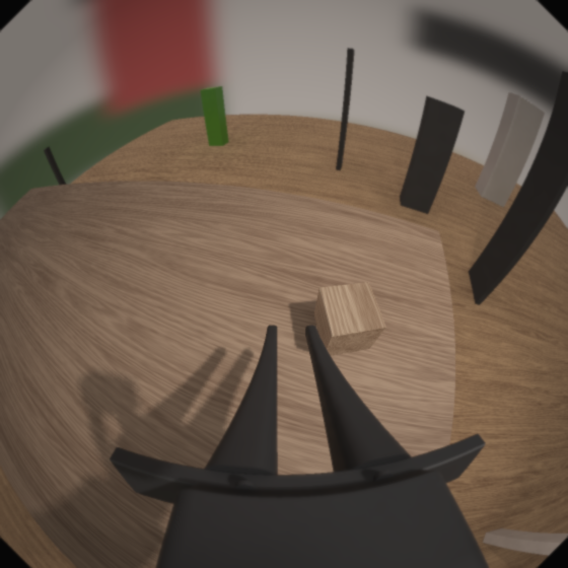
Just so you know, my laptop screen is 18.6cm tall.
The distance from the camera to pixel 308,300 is 27.6cm.
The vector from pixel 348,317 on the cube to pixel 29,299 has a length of 56.6cm.
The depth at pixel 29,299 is 27.2cm.
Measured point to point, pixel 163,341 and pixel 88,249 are 29.7cm apart.
